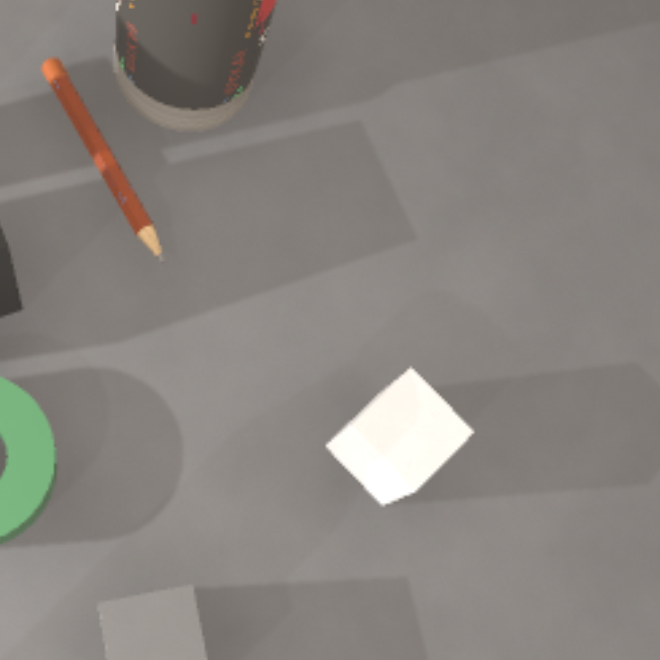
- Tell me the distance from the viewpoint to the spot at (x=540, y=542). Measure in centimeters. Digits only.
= 34.5
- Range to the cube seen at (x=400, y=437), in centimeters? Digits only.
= 30.6
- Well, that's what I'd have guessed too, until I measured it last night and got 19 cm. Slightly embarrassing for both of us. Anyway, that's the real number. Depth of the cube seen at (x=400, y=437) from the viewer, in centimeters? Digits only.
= 19
